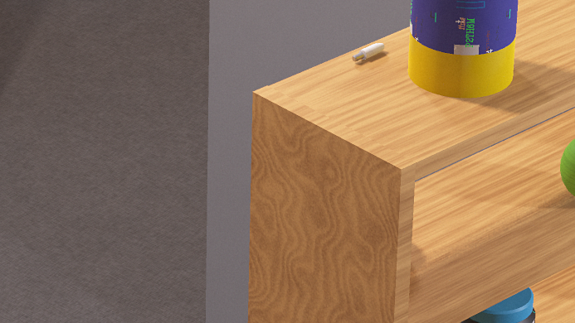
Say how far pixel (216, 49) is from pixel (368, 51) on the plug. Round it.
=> 1.7 m.
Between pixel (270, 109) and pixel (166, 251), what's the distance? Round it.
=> 2.3 m.
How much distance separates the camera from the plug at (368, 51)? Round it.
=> 2.6 m.
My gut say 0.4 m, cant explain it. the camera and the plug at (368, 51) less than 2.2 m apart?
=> No.
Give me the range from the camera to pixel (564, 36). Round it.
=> 2.7 m.
